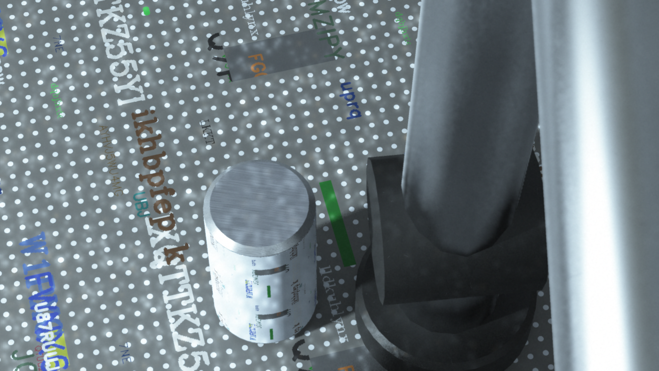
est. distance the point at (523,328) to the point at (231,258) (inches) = 8
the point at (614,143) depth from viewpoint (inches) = 17
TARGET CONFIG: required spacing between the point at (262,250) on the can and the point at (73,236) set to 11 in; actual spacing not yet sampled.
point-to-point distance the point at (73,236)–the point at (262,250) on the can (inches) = 8
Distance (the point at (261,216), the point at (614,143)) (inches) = 22
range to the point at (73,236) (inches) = 44
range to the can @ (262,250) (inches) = 38
